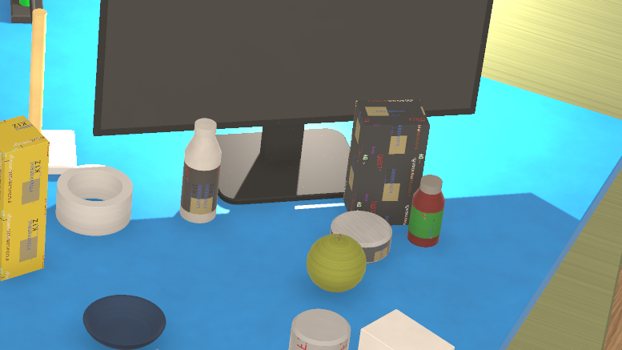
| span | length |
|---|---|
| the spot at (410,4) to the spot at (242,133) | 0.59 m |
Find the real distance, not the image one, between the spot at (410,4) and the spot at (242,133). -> 0.59 m.
